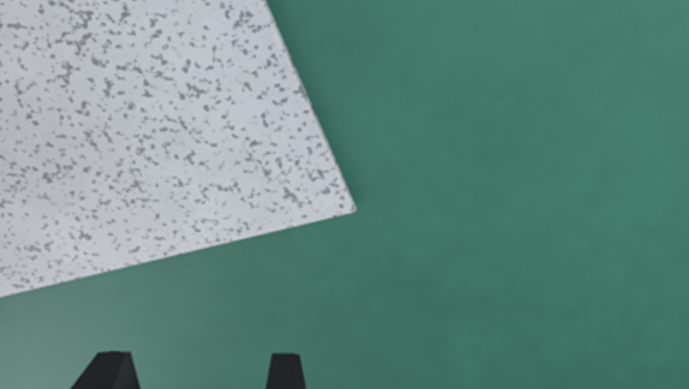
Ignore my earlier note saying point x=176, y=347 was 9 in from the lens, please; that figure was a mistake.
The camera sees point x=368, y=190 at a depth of 12 in.
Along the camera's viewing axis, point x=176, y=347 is 15 in out.
